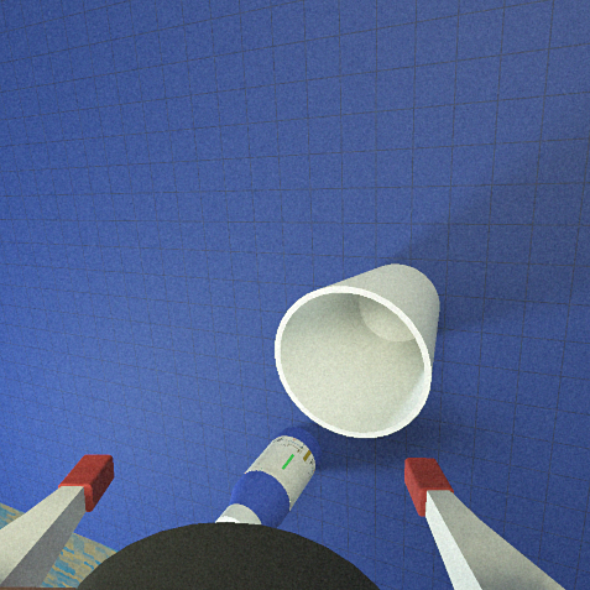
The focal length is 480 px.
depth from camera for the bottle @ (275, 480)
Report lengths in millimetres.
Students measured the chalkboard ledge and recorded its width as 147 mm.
About 344 mm.
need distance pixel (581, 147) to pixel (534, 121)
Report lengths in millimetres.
About 29 mm.
